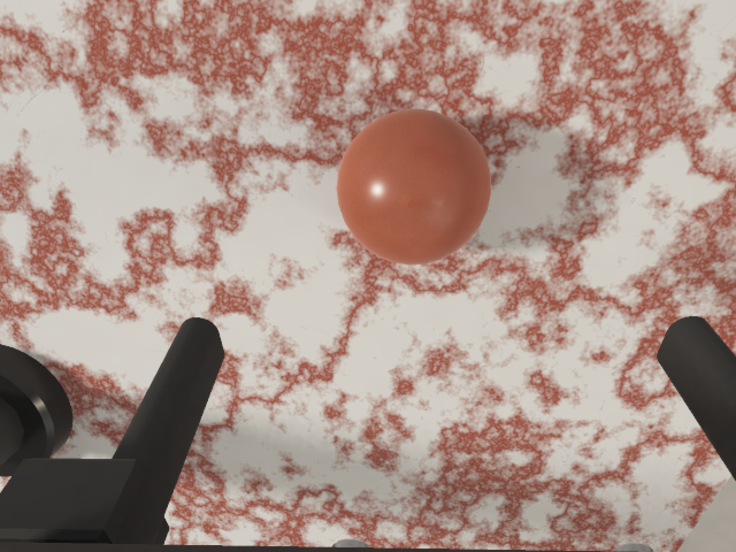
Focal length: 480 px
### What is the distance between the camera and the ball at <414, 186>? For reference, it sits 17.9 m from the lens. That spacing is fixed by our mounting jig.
It looks closer to 17.9 cm, so I'd double-check that 17.9 m.

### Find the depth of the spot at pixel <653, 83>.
roughly 21.9 cm

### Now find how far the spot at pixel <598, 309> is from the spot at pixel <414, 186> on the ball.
roughly 14.2 cm

